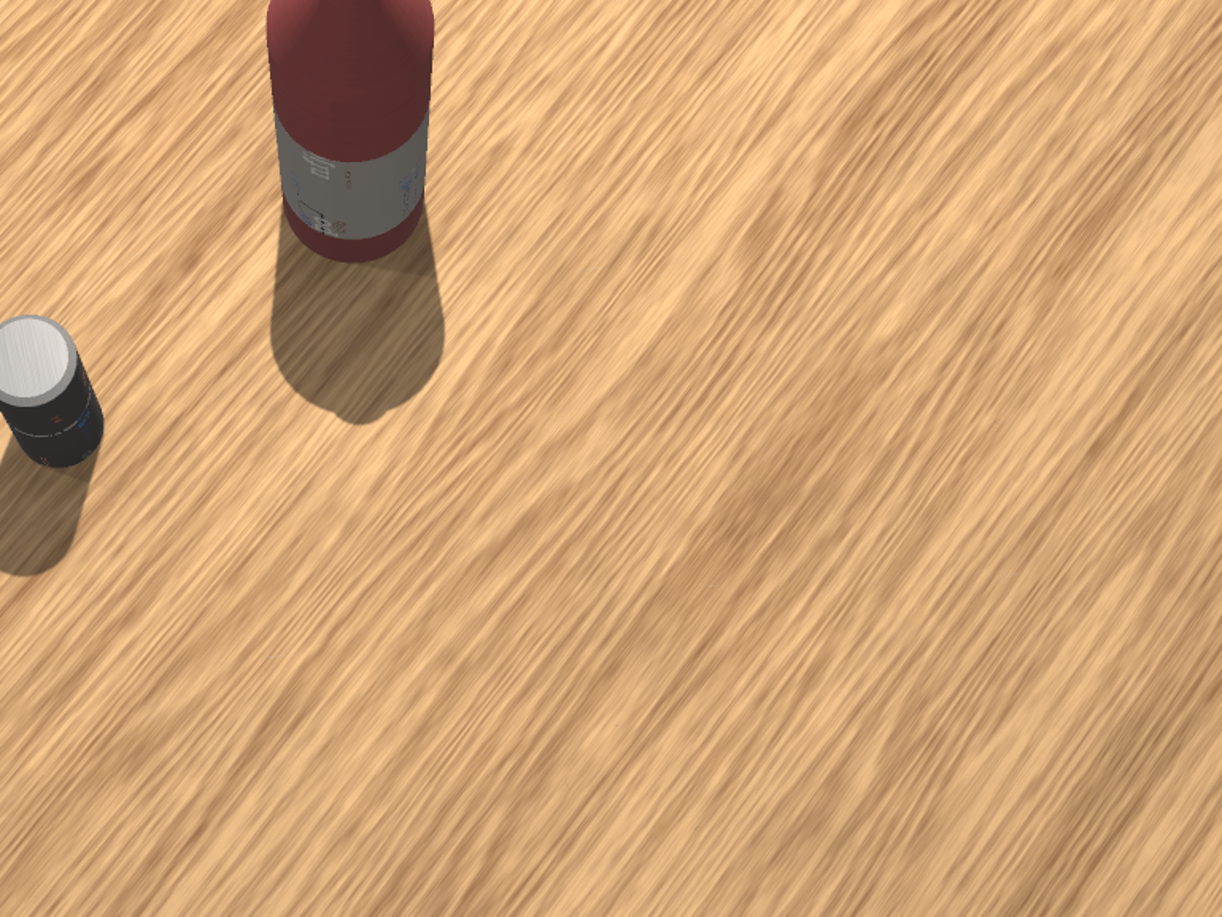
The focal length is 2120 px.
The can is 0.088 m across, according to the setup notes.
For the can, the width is 0.088 m.
